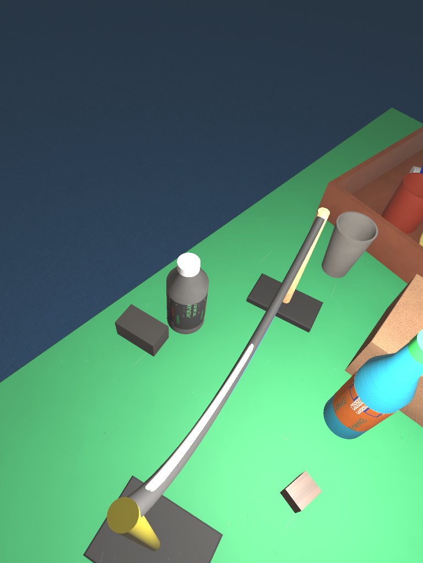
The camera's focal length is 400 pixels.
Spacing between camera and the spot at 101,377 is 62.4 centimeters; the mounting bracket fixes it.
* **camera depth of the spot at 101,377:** 62.4 centimeters
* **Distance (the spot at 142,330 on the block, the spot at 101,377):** 9.8 centimeters
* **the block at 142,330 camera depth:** 63.4 centimeters
